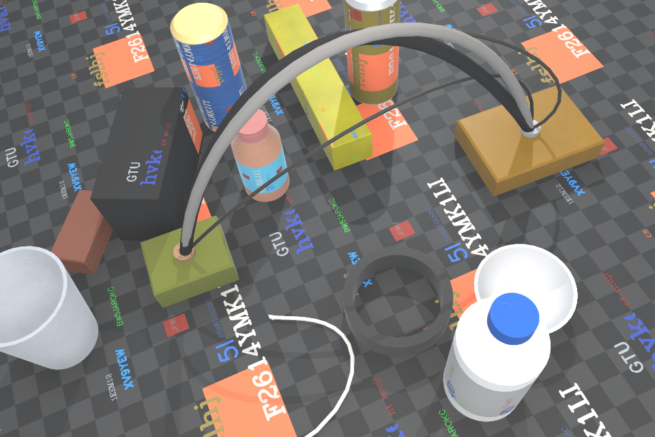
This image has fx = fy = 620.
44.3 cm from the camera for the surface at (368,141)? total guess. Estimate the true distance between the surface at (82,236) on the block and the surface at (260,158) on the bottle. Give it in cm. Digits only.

18.4

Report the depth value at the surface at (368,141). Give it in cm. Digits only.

61.1

